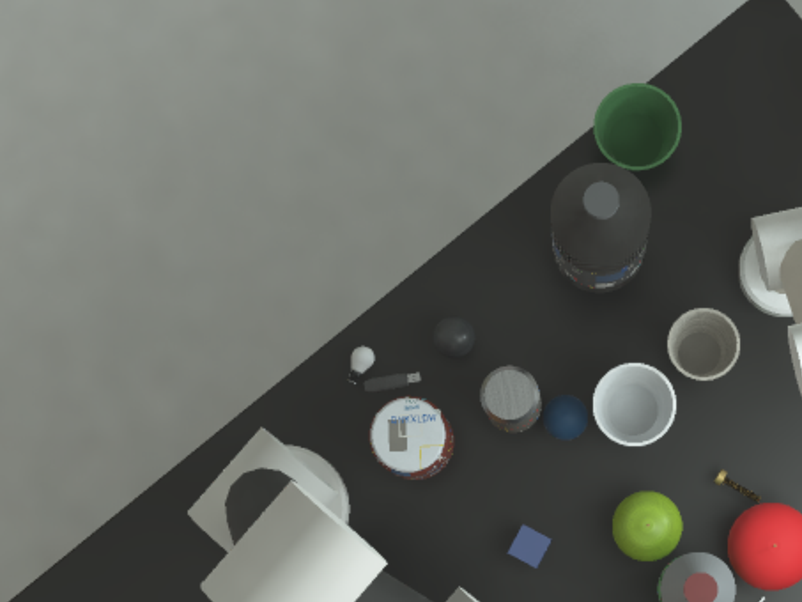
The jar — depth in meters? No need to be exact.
about 2.4 m
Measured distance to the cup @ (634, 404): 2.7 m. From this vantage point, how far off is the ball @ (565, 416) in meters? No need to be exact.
about 2.7 m
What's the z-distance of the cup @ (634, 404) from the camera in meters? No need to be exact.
2.7 m
